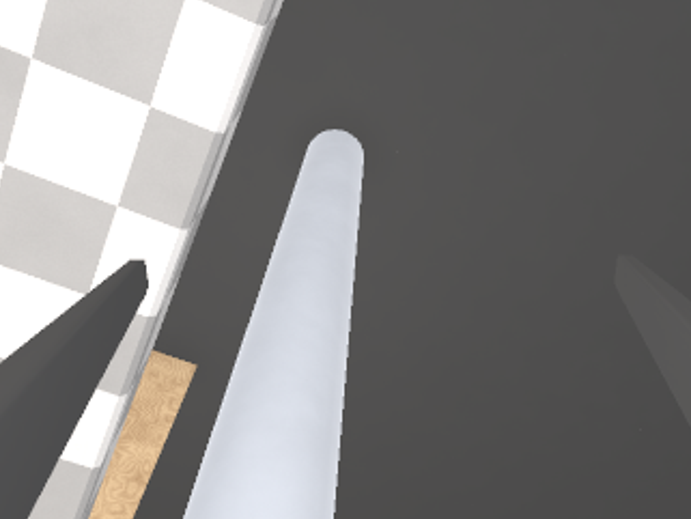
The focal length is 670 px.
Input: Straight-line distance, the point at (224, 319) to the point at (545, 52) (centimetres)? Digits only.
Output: 69.5
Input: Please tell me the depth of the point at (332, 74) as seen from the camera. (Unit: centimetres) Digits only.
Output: 98.6
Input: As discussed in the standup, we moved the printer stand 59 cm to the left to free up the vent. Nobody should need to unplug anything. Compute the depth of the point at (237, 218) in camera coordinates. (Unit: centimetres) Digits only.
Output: 110.8
